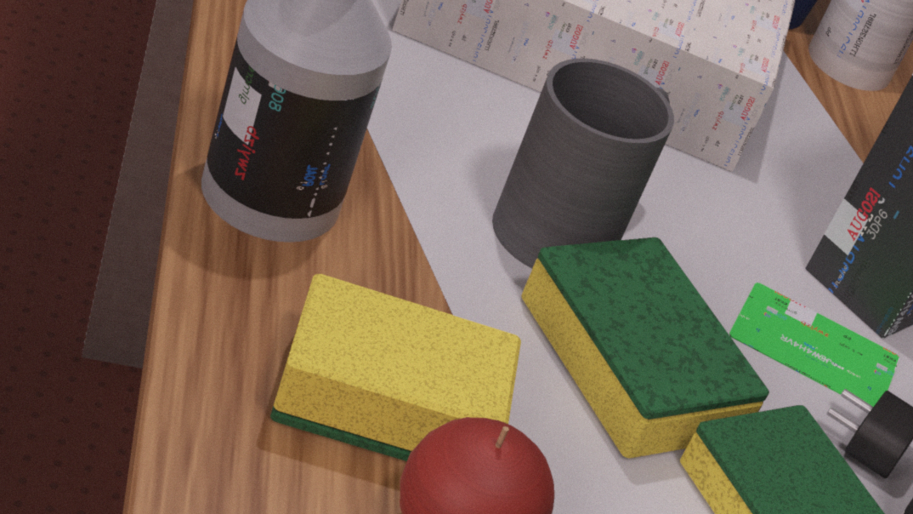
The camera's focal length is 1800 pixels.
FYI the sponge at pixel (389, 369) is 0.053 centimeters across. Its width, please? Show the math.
0.053 centimeters can't be right, so I'll go by the picture.
Depth: about 76.7 cm
Edges: (292, 346), (509, 412)
Size in the image = sqrt((509 - 292)^2 + (412 - 346)^2) = 227 px
Actual size = depth * size in the image / focal length = 76.7 * 227 / 1800 = 9.7 cm
